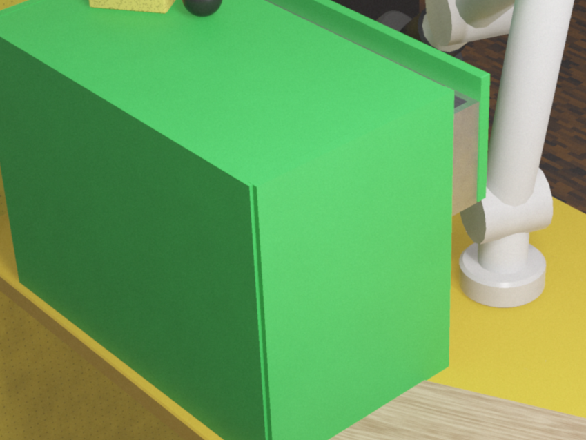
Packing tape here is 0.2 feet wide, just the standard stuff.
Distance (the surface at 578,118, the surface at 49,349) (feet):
6.3
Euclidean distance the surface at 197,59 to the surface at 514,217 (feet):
1.3
